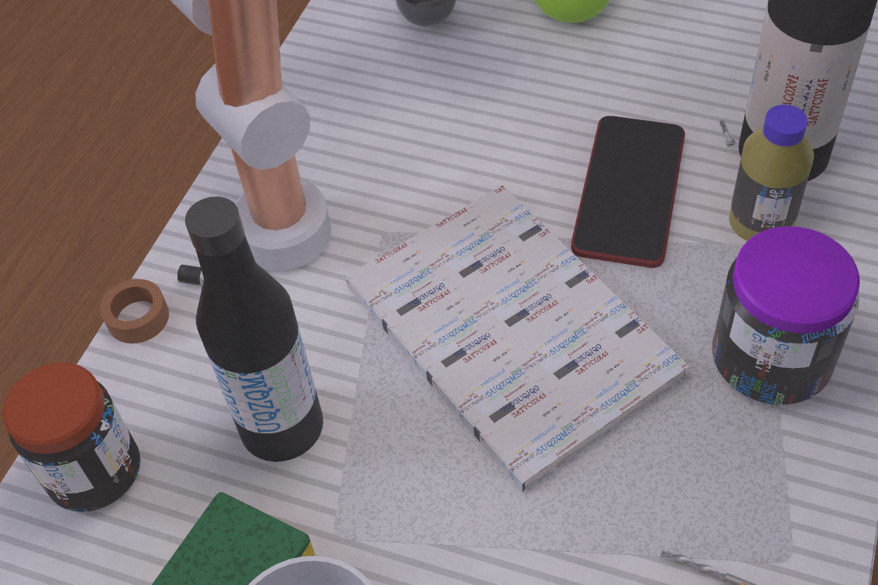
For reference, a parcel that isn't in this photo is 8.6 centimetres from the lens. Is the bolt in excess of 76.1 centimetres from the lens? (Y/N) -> Y
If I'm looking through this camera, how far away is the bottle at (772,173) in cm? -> about 85.9 centimetres
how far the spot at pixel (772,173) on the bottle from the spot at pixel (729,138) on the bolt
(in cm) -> about 13 centimetres
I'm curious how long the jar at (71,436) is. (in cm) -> about 10.6 centimetres
